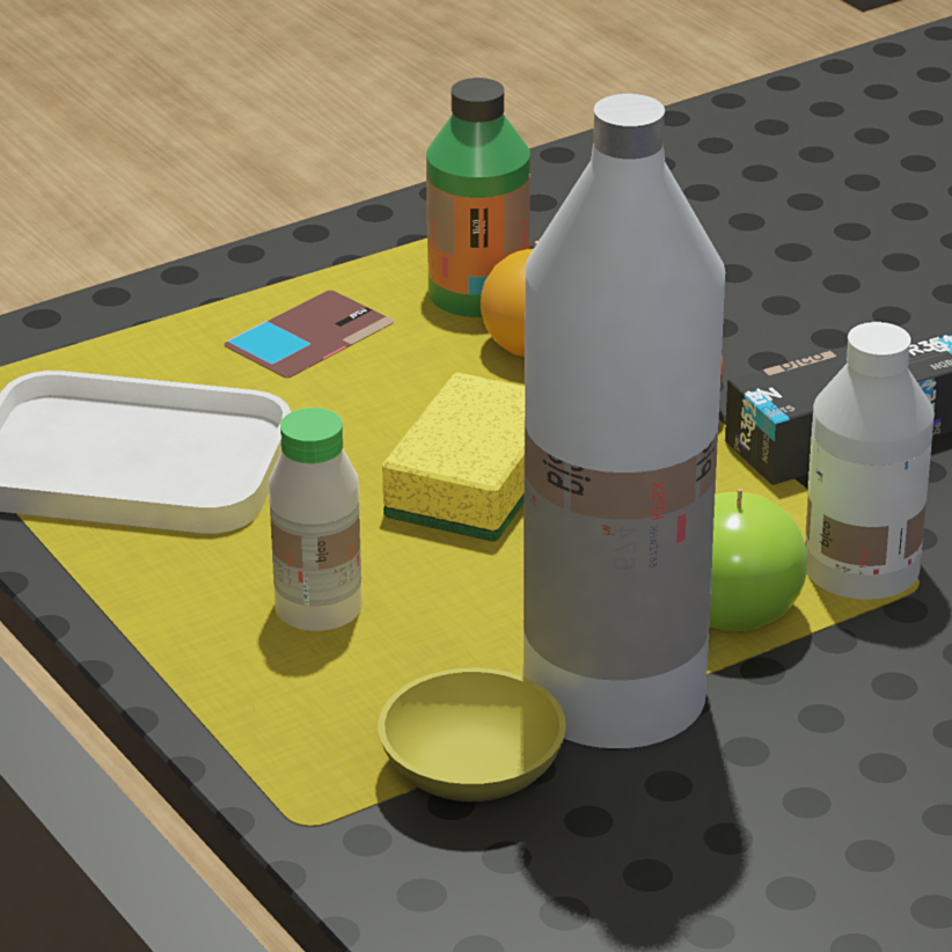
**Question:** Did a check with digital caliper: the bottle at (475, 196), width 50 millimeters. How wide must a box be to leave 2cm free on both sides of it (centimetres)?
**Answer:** It works out to 9cm.

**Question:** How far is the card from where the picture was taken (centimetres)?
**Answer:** It's 152cm away.

